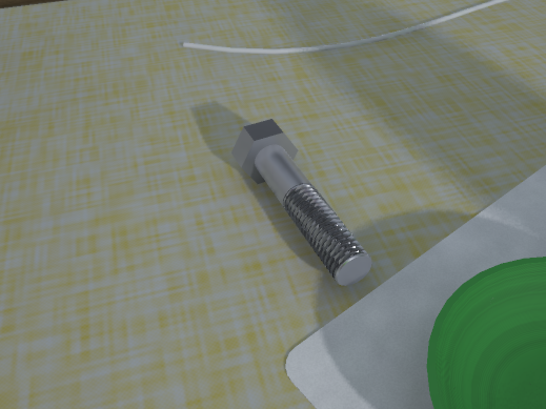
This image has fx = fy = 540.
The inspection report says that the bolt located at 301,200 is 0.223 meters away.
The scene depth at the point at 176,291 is 0.214 meters.
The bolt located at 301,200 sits 0.223 meters from the camera.
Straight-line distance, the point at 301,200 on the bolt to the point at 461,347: 0.084 meters.
